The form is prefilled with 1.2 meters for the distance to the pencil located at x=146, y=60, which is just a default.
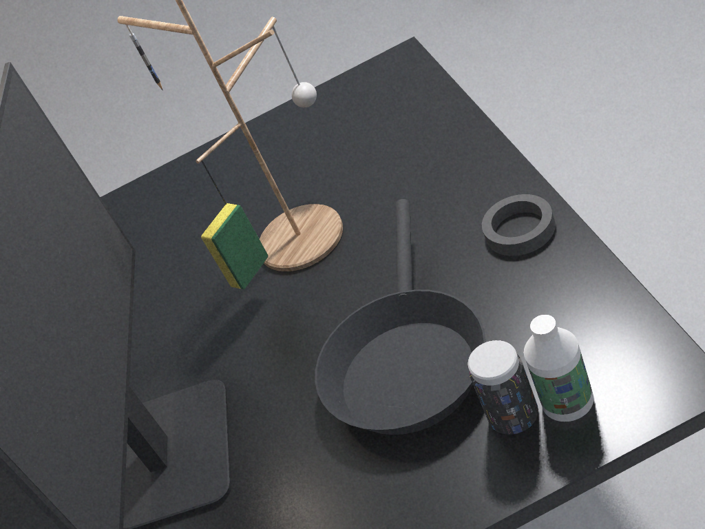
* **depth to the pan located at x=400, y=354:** 1.49 meters
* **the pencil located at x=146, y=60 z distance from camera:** 1.59 meters
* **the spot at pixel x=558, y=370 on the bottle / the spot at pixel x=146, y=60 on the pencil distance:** 0.77 meters
